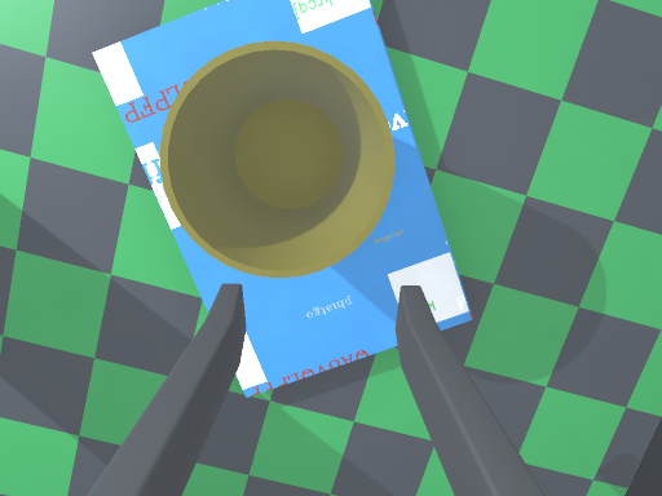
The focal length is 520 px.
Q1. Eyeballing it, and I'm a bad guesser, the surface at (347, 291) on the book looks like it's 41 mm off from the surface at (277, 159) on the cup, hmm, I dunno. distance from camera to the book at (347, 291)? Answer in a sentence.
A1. The depth of the book at (347, 291) is 282 mm.

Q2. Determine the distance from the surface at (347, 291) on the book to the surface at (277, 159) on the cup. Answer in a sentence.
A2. A straight line from the surface at (347, 291) on the book to the surface at (277, 159) on the cup would be 80 mm long.

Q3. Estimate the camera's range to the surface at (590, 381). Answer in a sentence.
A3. The camera sees the surface at (590, 381) at a depth of 313 mm.

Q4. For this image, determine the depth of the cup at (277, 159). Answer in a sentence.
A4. The cup at (277, 159) sits 261 mm from the camera.

